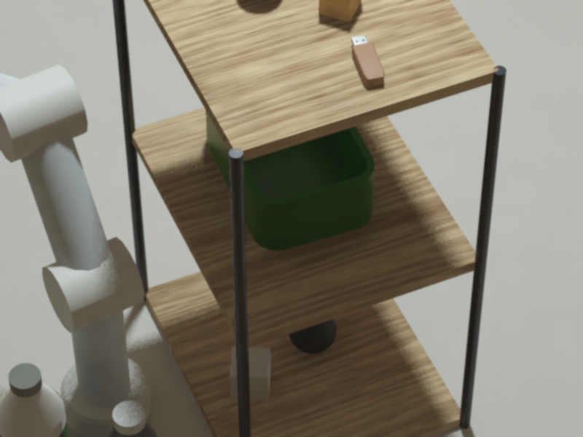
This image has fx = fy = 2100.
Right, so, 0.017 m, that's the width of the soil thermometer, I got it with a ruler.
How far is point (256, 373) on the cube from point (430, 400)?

Around 0.2 m

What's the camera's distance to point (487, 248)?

Around 1.9 m

